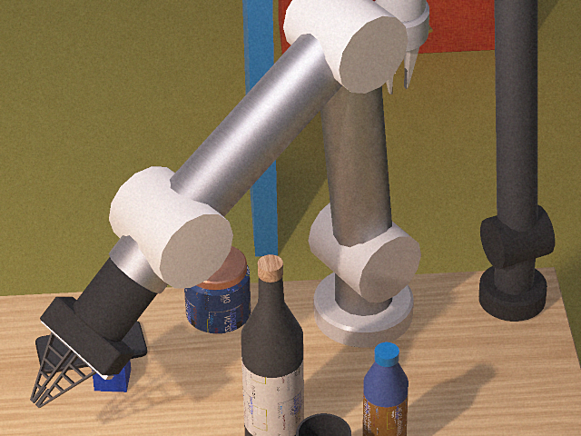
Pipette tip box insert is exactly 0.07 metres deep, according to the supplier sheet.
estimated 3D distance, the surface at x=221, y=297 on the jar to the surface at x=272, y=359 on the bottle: 0.27 metres
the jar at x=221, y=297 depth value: 2.53 metres
